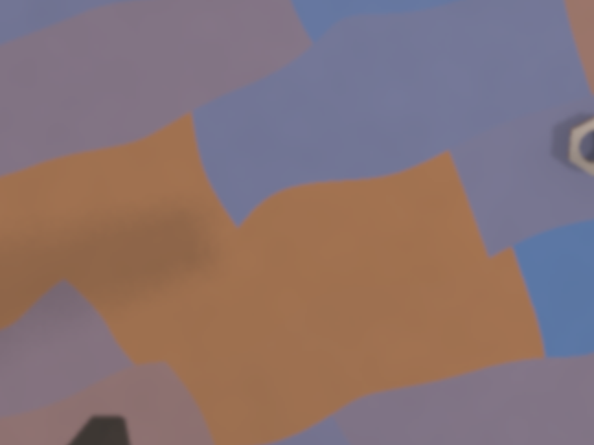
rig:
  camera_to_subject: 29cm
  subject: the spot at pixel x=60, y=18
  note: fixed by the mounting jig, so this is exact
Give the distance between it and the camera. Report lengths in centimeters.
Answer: 29cm
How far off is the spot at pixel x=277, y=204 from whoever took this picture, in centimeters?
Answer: about 28.3cm
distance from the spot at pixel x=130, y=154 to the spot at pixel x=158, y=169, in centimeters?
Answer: about 1.1cm
